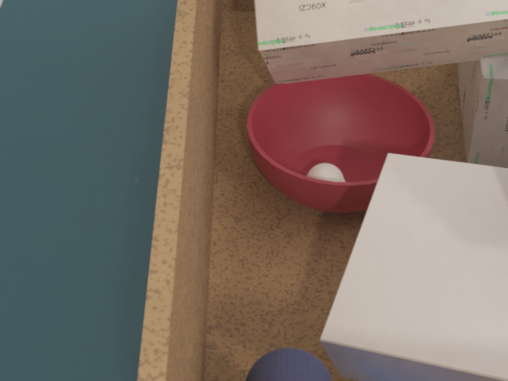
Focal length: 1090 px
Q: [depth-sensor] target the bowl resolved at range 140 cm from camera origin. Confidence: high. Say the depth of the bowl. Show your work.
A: Distance from the camera ≈ 140.0 cm (from the question)
So the depth is 140.0 cm.
